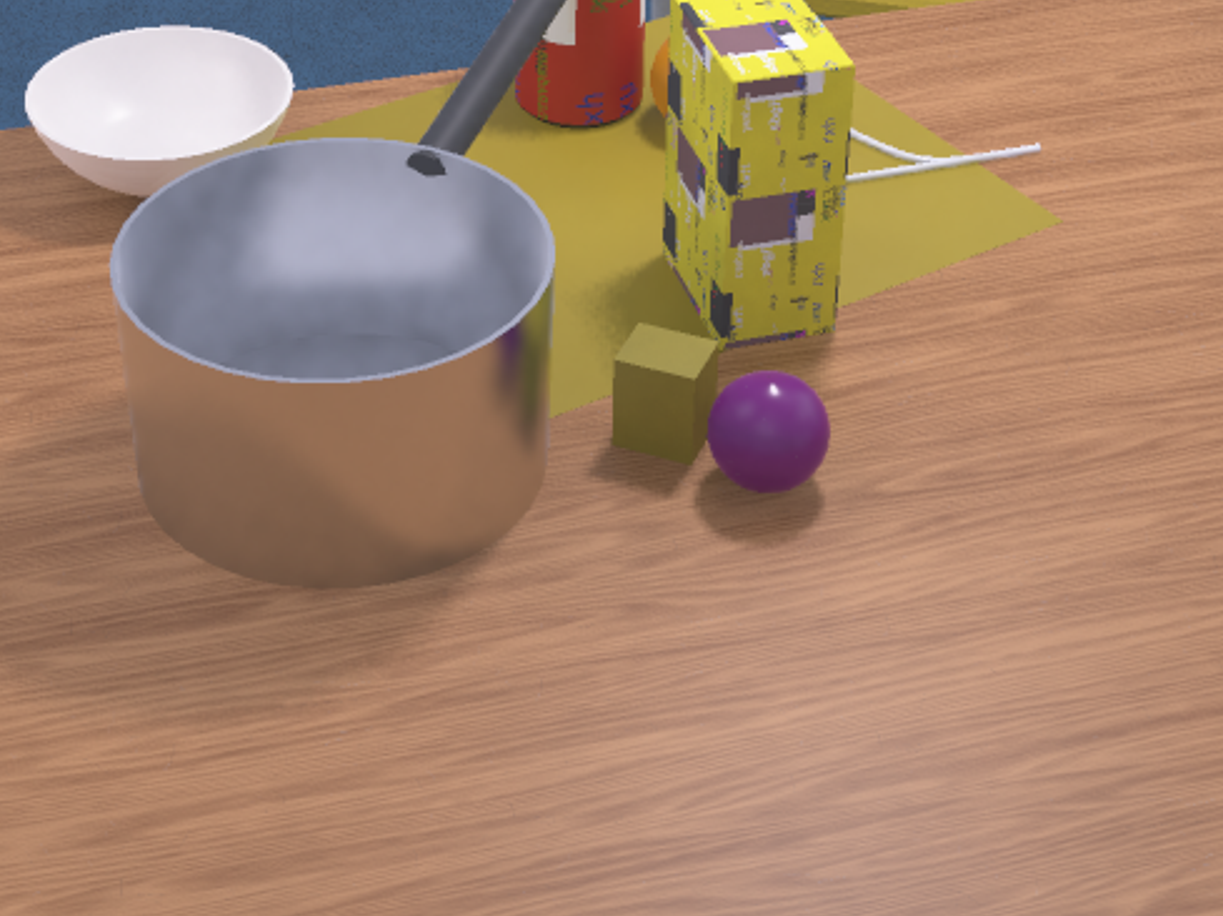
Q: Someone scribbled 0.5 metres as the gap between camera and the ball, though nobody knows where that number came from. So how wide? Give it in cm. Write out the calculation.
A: Depth ≈ 121.3 cm
Opposite edges: (709, 431), (829, 431)
Apparent size = 829 - 709 = 120 px
Focal length ≈ 2670 px
True size = depth * apparent size / focal length = 121.3 * 120 / 2670 = 5.5 cm
